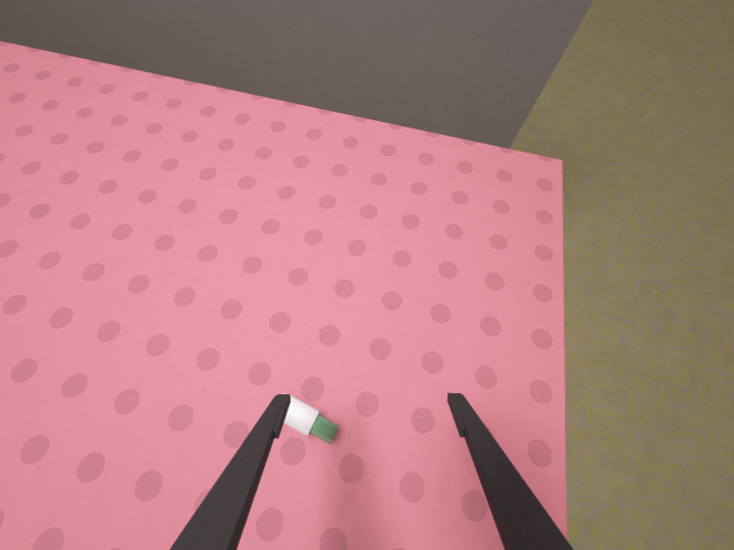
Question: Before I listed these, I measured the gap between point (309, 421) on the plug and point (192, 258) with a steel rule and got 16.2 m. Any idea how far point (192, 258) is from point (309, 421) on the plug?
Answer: It looks closer to 16.2 cm, so I'd double-check that 16.2 m.

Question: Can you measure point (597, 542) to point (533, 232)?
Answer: 111.2 cm

